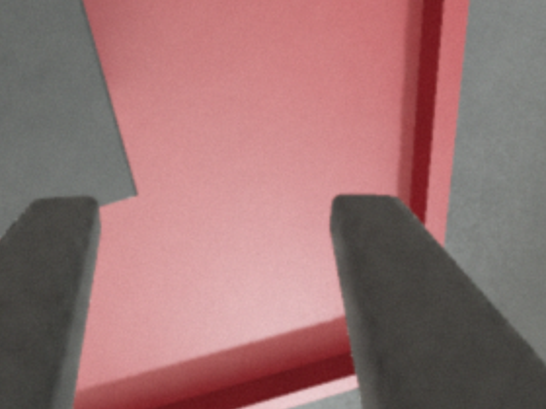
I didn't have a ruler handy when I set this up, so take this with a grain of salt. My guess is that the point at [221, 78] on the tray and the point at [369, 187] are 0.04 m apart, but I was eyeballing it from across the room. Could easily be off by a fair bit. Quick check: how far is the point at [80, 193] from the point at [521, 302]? It comes to 0.146 m.
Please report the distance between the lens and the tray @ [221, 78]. Approximately 0.14 m.
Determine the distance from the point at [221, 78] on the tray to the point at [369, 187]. About 0.046 m, straight-line.
